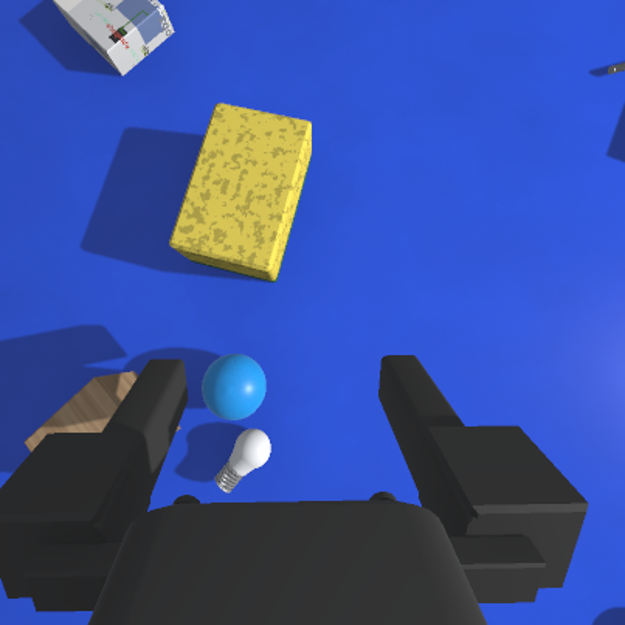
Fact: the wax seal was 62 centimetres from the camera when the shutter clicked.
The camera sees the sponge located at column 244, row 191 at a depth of 18.8 centimetres.
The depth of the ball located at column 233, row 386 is 18.4 centimetres.
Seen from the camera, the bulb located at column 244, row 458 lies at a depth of 19.6 centimetres.
